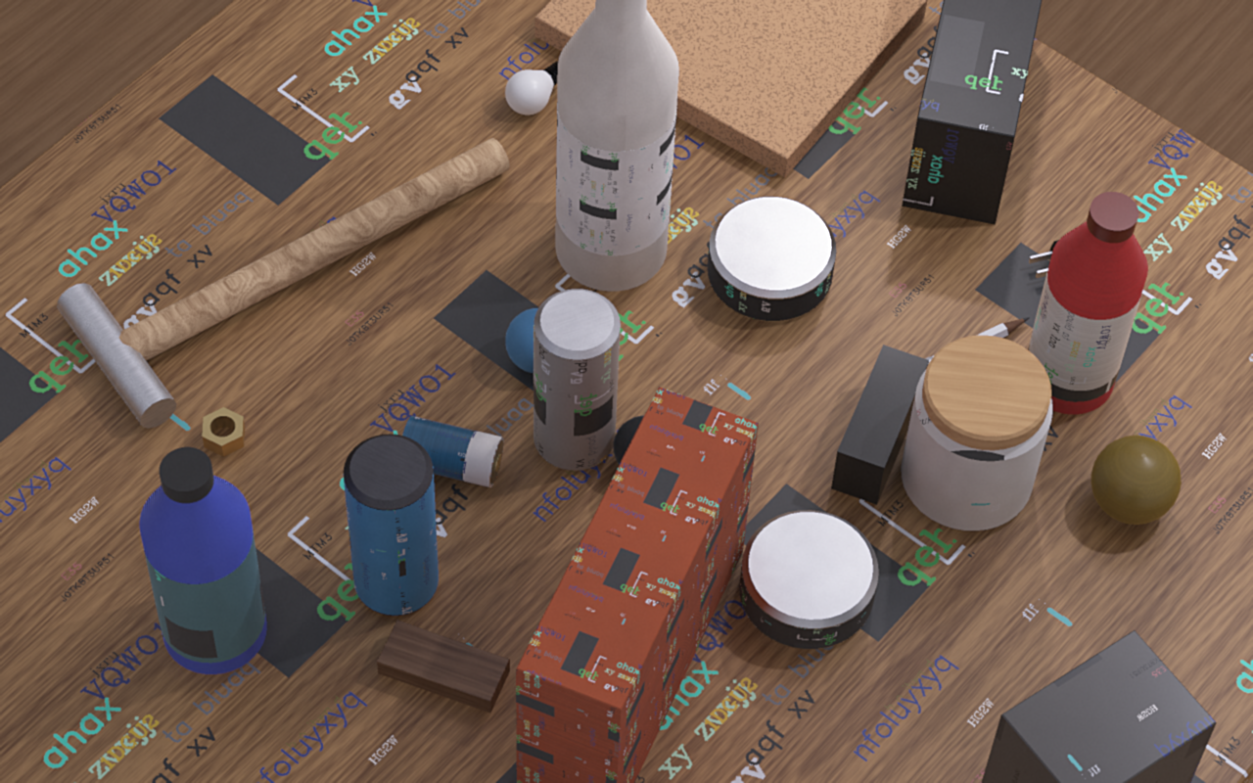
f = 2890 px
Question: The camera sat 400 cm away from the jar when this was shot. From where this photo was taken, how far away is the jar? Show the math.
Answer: Depth ≈ 400.0 cm (from the question)
So the depth is 400.0 cm.
